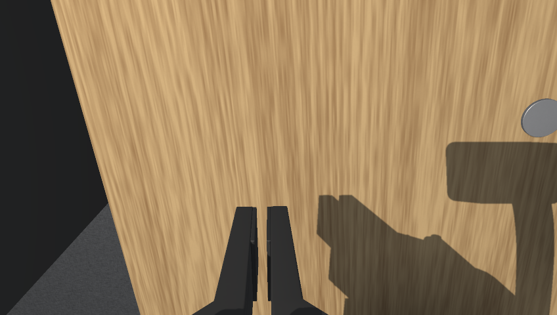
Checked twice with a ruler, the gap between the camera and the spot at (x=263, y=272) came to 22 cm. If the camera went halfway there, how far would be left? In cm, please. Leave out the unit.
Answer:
11
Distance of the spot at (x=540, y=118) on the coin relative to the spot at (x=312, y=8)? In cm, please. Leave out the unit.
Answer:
11.8
